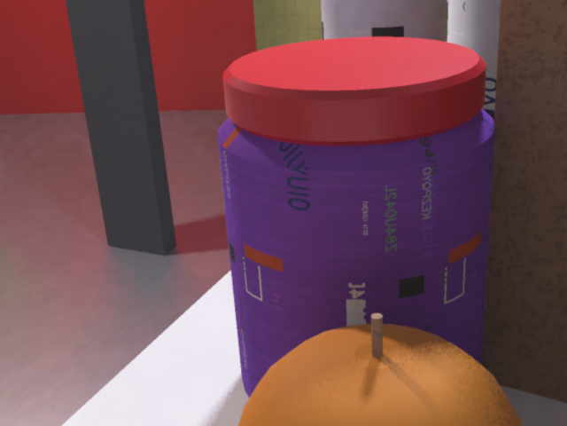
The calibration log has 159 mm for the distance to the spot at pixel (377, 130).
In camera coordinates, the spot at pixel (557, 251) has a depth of 193 mm.
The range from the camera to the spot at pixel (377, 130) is 159 mm.
